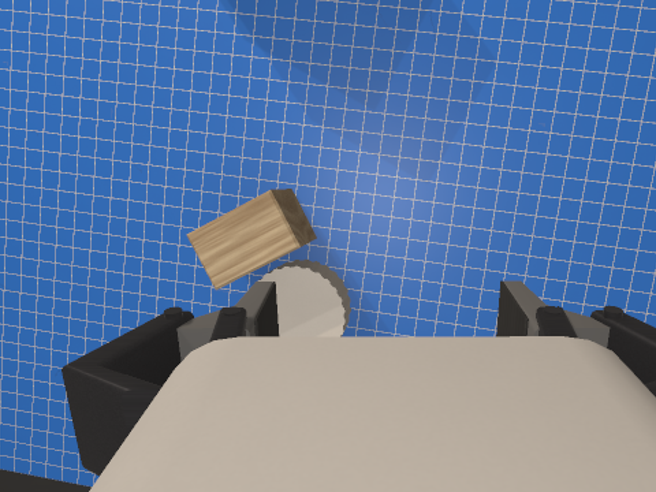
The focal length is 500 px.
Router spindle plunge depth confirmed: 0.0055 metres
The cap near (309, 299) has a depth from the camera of 0.26 metres.
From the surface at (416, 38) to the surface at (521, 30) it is 0.05 metres.
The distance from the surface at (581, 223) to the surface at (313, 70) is 0.16 metres.
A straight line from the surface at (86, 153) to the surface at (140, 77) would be 0.05 metres long.
